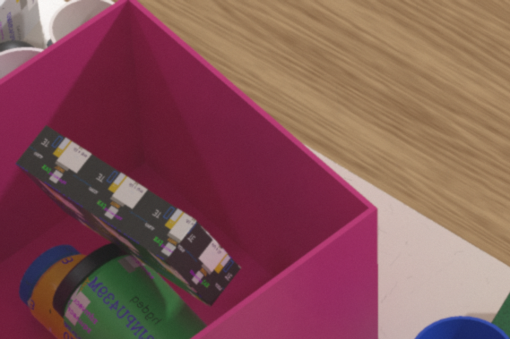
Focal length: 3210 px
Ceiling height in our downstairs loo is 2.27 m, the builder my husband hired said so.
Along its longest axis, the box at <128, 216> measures 0.2 m.
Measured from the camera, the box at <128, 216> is 2.47 m away.
